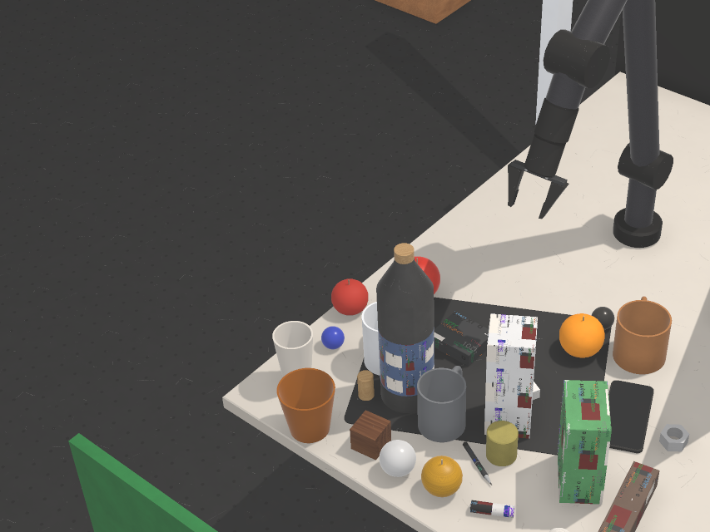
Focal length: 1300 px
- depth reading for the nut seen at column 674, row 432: 2.04 m
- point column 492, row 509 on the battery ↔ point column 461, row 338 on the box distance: 0.35 m
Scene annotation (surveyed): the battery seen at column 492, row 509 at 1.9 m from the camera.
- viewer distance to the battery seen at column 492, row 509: 1.9 m
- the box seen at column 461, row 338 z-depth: 2.15 m
